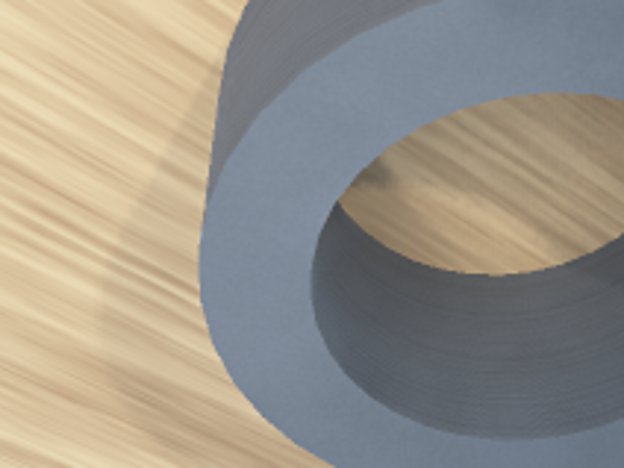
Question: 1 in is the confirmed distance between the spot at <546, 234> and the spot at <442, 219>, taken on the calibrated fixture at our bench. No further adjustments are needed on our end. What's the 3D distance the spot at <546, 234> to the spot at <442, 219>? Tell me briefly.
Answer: Measured in 3D, the distance from the spot at <546, 234> to the spot at <442, 219> is 1 in.

